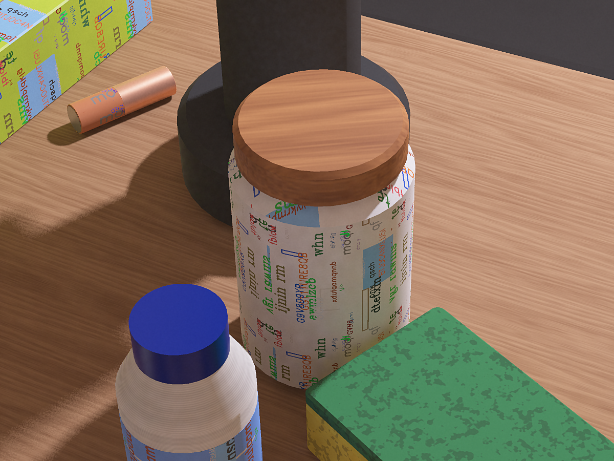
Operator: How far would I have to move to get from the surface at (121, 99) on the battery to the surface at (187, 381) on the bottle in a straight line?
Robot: About 24.3 centimetres
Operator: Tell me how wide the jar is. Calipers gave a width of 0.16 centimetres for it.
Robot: It looks closer to 6.3 centimetres, so I'd double-check that 0.16 centimetres.
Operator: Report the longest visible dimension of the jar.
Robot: About 10.7 centimetres
